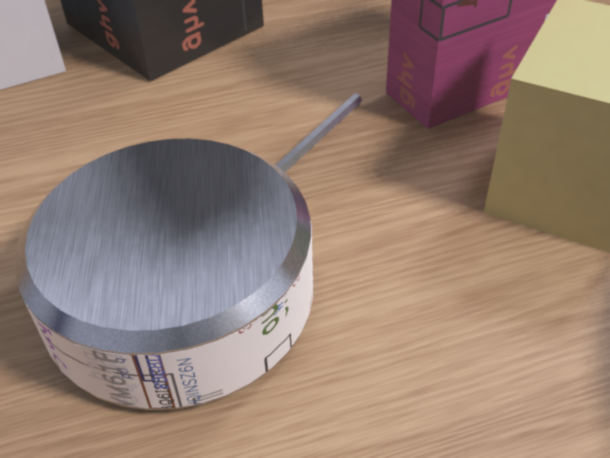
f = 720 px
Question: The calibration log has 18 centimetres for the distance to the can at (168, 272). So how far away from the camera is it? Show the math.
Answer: Depth ~ 18.0 cm (as stated)
No estimate is needed, so the answer is 18.0 cm.
